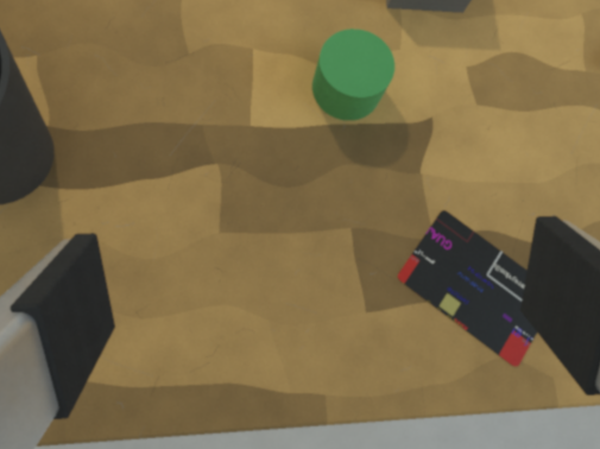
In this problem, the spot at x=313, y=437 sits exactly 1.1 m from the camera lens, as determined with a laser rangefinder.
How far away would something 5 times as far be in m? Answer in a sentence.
It works out to 5.5 m.

